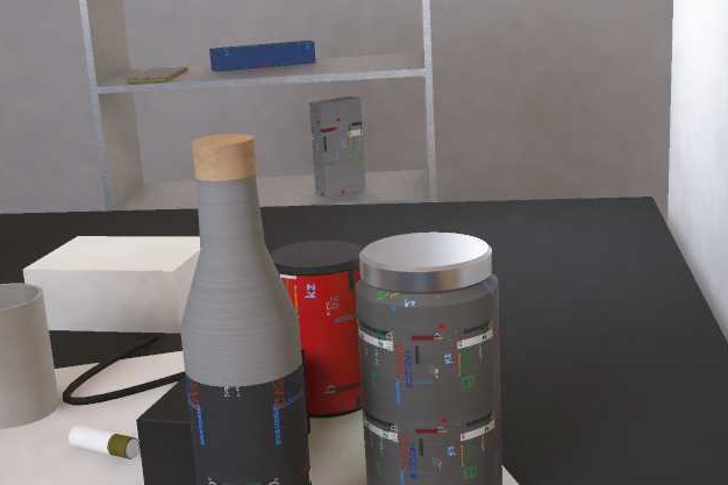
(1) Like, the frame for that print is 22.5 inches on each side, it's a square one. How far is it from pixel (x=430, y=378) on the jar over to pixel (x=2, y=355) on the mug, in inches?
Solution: 13.4
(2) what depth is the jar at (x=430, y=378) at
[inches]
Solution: 23.5
